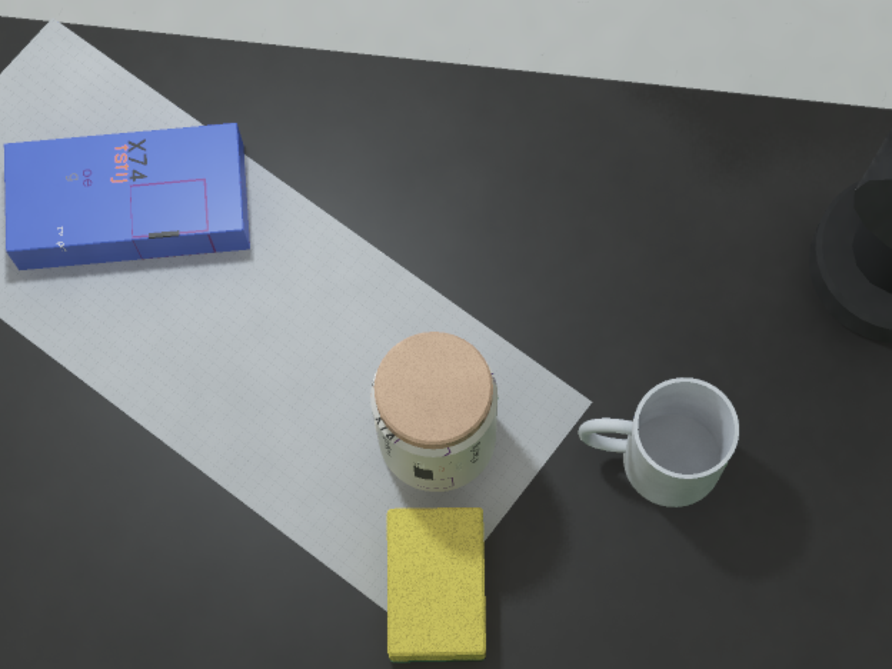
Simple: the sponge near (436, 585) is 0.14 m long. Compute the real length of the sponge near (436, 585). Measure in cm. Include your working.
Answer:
Real size = 14.0 cm, as given
No estimate is needed, so the answer is 14.0 cm.
